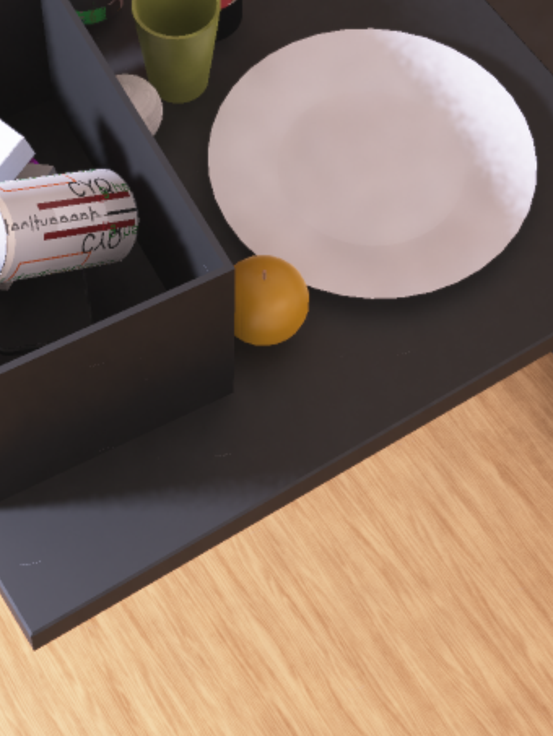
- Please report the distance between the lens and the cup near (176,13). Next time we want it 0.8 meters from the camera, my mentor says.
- 1.5 meters.
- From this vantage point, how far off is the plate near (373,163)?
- It's roughly 1.5 meters from the lens.
